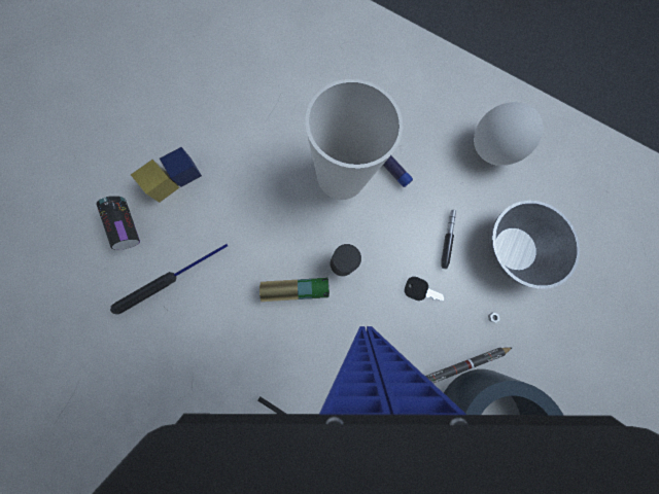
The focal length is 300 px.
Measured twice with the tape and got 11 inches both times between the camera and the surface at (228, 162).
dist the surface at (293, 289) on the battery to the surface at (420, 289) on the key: 4 inches
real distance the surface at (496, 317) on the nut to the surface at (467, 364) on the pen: 2 inches
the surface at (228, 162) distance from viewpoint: 11 inches
